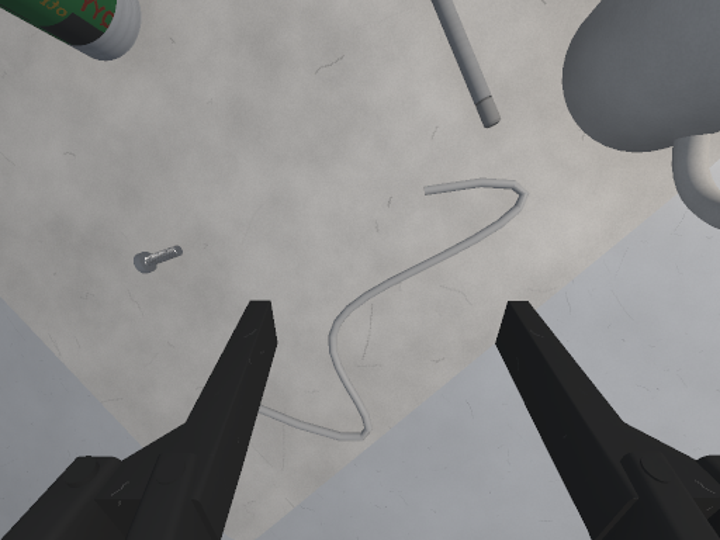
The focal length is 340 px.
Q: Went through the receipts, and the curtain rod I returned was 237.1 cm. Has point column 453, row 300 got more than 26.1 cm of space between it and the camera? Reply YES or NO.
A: NO.
